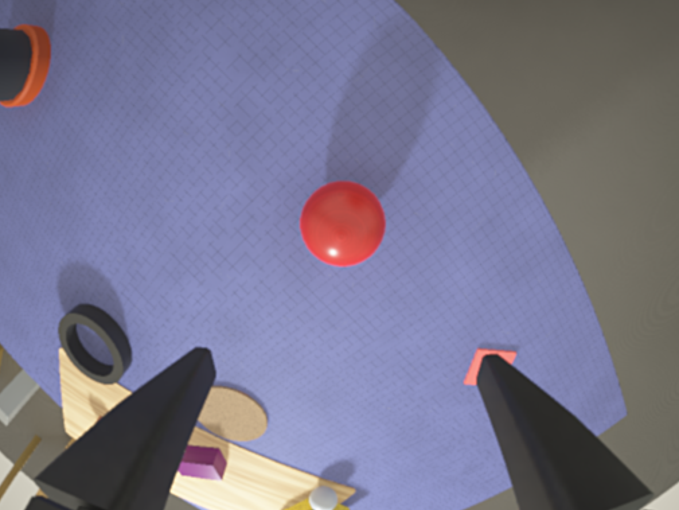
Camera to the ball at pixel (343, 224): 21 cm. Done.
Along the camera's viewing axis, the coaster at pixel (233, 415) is 35 cm out.
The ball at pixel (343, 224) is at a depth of 21 cm.
